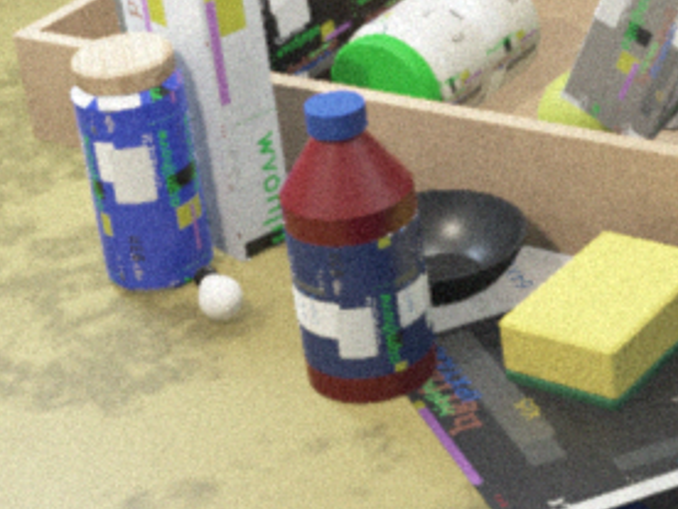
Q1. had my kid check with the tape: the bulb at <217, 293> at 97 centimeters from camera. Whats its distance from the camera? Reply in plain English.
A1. The camera is separated from the bulb at <217, 293> by 97 centimeters.

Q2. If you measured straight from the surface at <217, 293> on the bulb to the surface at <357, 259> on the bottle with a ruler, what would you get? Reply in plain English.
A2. Measured in 3D, the distance from the surface at <217, 293> on the bulb to the surface at <357, 259> on the bottle is 12.1 centimeters.

